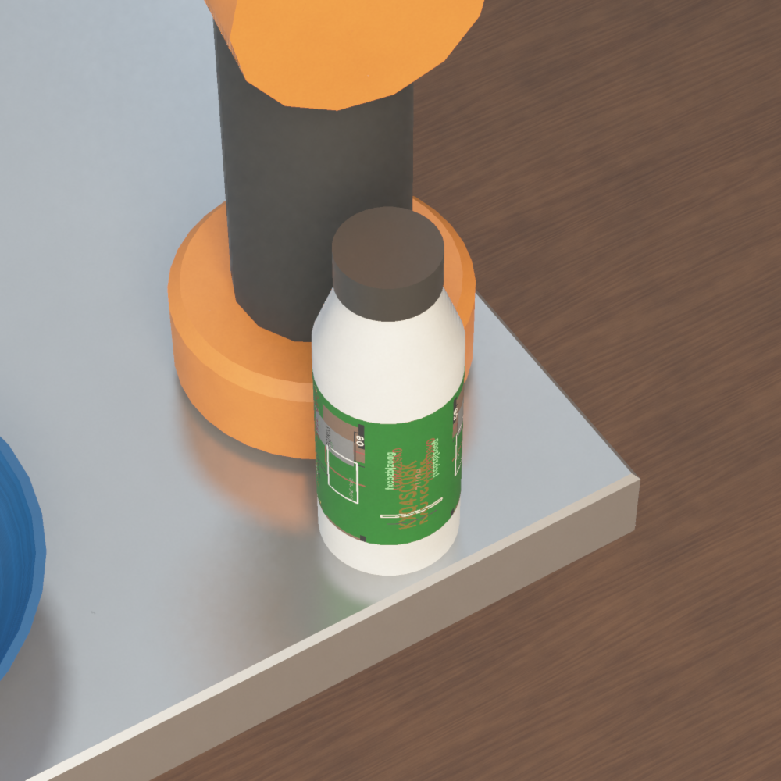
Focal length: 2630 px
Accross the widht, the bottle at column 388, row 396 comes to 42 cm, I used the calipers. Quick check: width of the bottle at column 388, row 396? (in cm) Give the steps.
42 cm can't be right, so I'll go by the picture.
Distance ≈ 73.2 cm
Endpoints: (313, 391), (463, 391)
Apparent size = 463 - 313 = 150 px
Real size = distance · apparent size / focal length = 73.2 · 150 / 2630 = 4.2 cm
